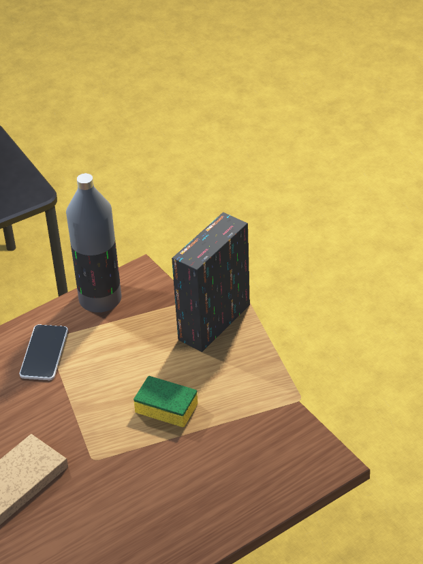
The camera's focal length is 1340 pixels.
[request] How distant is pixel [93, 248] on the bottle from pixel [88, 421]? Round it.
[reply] I get 34 cm.
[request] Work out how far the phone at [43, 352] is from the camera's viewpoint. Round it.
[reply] Approximately 263 cm.
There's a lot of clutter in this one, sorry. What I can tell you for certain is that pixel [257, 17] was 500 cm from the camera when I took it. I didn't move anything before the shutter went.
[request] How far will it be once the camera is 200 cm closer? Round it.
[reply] That comes to 300 cm.
